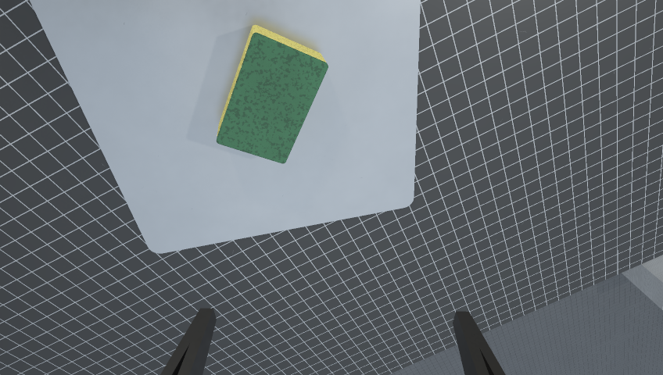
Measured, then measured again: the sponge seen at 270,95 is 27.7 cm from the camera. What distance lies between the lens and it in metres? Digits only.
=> 0.277
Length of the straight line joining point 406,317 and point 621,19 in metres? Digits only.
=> 0.381
